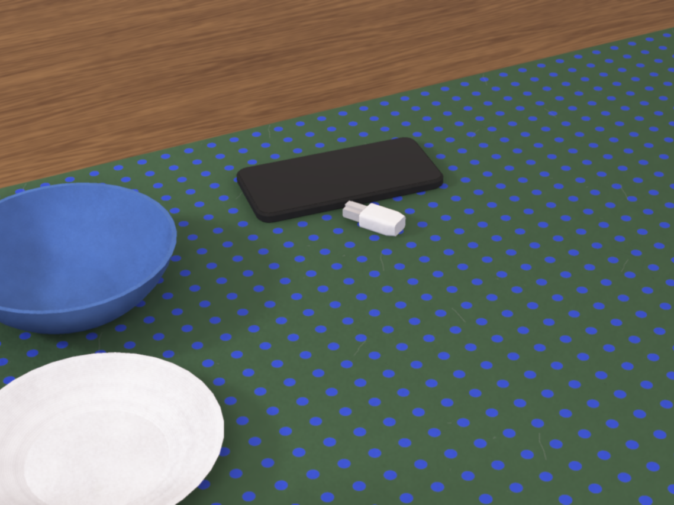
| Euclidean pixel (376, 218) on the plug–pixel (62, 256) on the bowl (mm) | 214 |
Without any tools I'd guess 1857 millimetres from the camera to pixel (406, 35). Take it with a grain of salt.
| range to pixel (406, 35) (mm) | 2663 |
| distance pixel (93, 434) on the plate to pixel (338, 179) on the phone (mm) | 295 |
